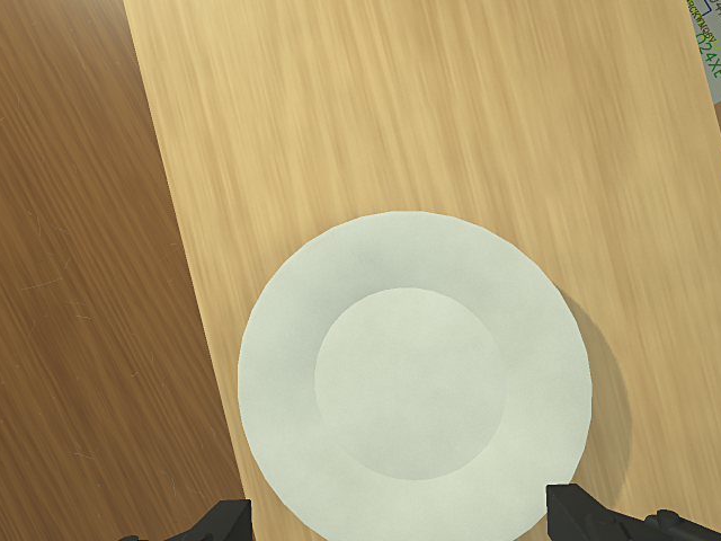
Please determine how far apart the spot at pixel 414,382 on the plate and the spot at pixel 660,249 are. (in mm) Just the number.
142
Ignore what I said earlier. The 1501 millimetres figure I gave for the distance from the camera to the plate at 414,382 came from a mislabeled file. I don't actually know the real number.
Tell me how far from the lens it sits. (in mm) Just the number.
255
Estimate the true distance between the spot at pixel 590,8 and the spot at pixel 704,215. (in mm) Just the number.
118
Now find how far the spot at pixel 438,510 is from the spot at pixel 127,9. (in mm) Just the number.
331
